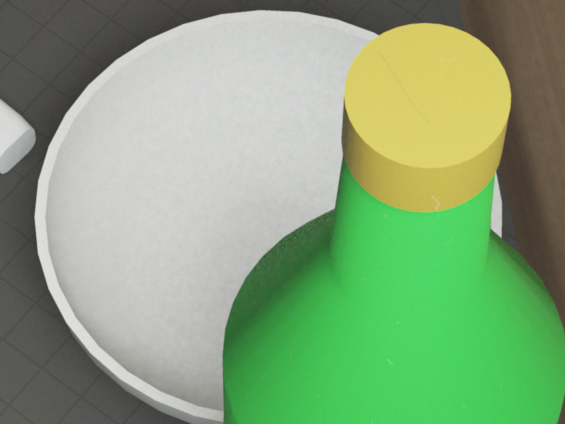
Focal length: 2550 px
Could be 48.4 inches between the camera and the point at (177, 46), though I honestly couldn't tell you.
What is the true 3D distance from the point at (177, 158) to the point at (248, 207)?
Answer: 1 inch.
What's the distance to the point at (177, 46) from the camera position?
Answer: 30 inches.
